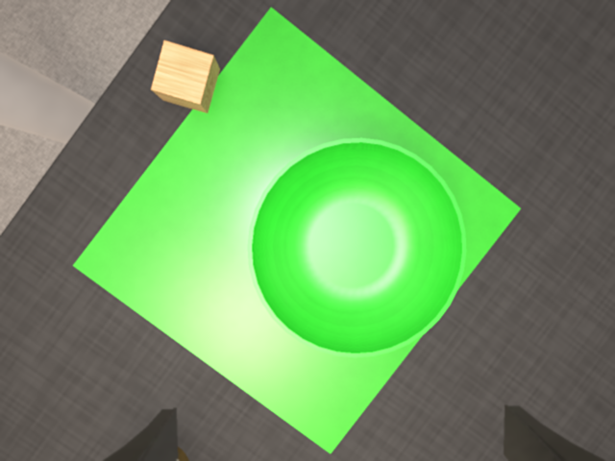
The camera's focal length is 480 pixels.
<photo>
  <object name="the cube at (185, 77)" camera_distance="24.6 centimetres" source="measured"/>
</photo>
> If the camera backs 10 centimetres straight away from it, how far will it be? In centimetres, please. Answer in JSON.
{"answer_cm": 34.6}
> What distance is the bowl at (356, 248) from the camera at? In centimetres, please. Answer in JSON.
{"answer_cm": 27.8}
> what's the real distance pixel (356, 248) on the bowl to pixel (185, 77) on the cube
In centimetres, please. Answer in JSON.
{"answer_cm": 13.2}
